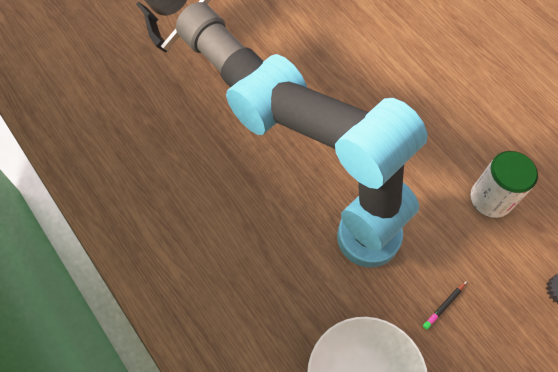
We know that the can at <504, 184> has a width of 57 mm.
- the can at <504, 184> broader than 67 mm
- no
